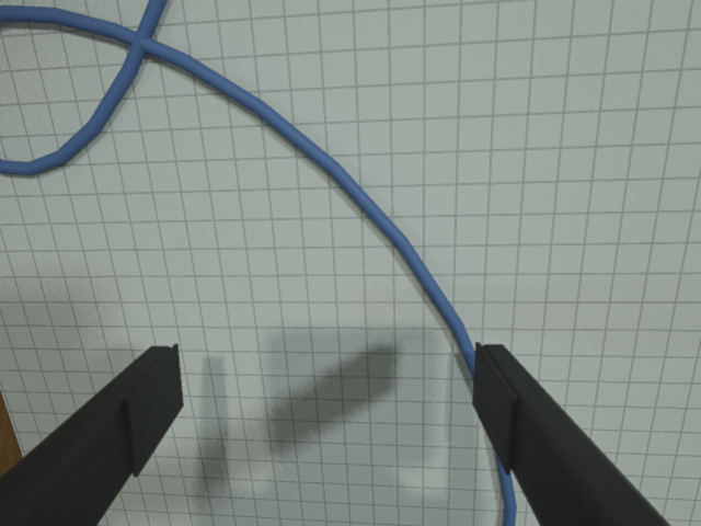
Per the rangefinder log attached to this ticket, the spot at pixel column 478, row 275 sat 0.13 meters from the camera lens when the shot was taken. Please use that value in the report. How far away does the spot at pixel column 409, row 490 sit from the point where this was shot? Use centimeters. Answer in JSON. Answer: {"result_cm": 15.7}
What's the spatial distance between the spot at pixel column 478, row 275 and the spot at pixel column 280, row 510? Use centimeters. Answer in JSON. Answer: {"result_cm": 10.6}
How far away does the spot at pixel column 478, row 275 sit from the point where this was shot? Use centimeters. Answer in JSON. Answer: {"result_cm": 13}
